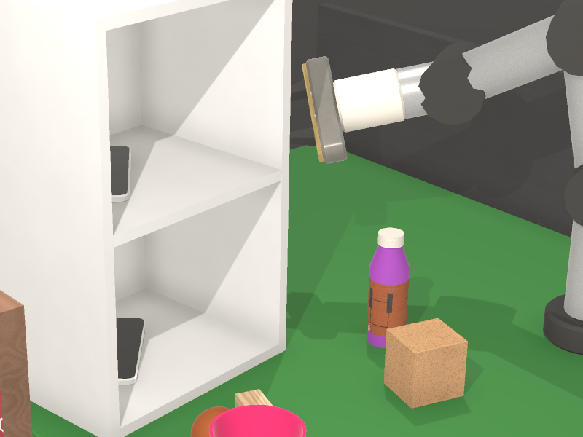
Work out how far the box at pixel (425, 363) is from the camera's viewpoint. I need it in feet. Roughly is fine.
5 feet
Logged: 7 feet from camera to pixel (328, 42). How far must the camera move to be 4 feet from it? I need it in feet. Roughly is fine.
3 feet
